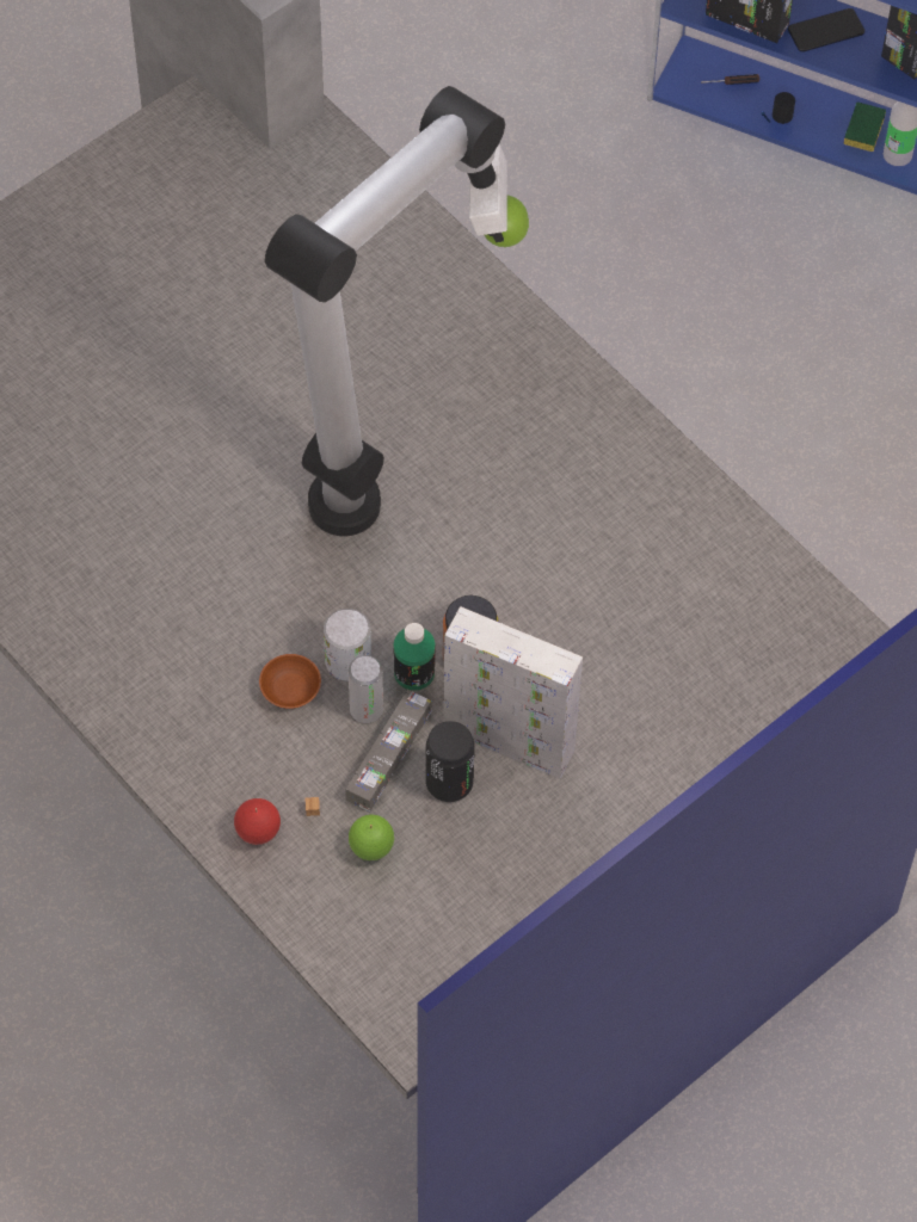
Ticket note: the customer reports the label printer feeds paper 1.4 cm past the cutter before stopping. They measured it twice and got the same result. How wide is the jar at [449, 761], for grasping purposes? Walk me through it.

Distance from the camera ~ 504.2 cm
Endpoints: (425, 760), (473, 762)
Apparent span = sqrt((473 - 425)**2 + (762 - 760)**2) = 48 px
Focal length ~ 3310 px
Real span = distance from the camera * apparent span / focal length = 504.2 * 48 / 3310 = 7.3 cm
